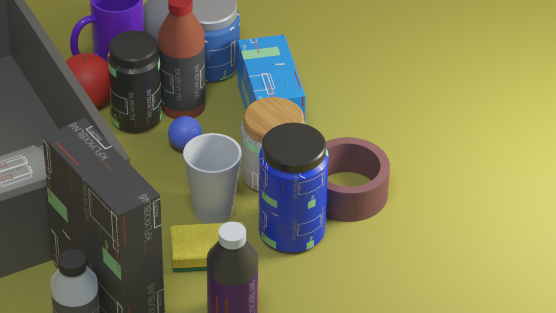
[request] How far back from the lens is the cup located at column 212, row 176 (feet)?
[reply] 7.3 feet.
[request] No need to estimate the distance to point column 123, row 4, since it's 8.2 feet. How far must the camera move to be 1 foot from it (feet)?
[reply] 7.2 feet.
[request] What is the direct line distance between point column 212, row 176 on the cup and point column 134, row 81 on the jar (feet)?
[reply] 0.6 feet.
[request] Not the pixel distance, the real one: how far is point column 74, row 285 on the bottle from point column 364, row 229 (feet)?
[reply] 1.3 feet.
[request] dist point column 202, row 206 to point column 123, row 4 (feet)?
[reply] 1.2 feet.
